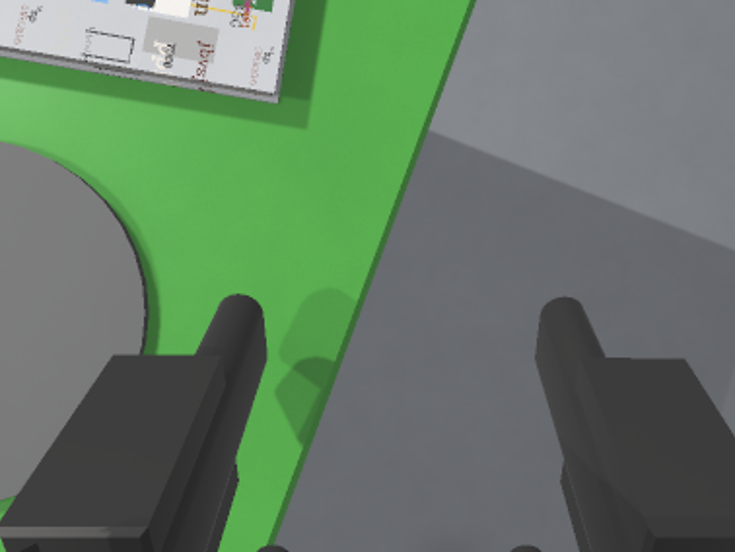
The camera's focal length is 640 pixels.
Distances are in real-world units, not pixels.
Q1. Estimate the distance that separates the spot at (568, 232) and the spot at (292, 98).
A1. 0.729 m

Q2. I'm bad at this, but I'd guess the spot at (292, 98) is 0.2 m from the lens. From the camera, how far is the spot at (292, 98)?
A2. 0.189 m

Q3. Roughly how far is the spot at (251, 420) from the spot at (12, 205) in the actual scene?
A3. 0.088 m

